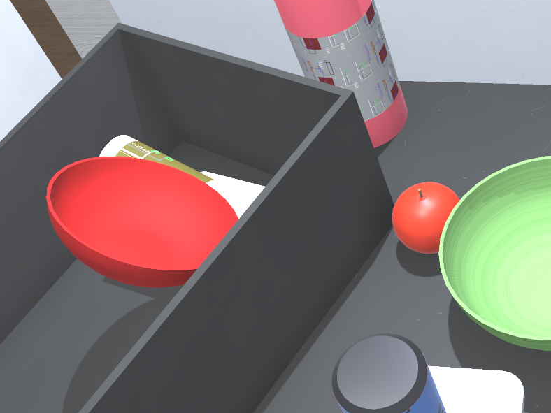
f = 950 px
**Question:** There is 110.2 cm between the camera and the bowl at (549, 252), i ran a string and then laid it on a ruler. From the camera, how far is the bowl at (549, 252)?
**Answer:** 110.2 cm from the camera.

